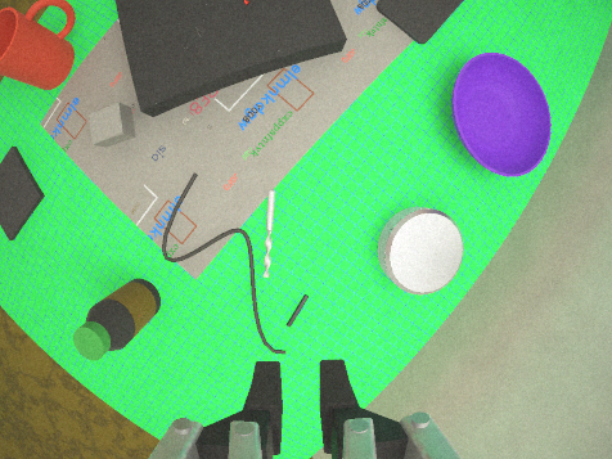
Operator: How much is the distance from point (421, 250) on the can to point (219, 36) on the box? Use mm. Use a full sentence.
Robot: A straight line from point (421, 250) on the can to point (219, 36) on the box would be 275 mm long.
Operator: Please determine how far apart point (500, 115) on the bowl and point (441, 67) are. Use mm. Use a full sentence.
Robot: Between point (500, 115) on the bowl and point (441, 67), the distance is 87 mm.
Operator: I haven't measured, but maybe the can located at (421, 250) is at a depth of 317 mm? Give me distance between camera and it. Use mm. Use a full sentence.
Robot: The z-distance from the camera to the can located at (421, 250) is 303 mm.
